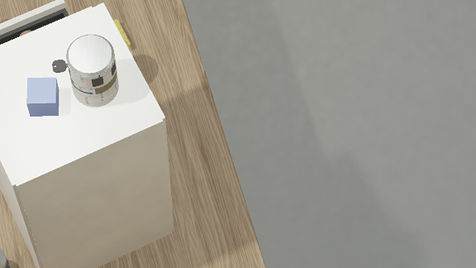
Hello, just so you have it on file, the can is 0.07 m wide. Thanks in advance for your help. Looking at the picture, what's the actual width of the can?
0.07 m.

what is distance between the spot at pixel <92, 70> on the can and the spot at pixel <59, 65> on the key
0.14 m.

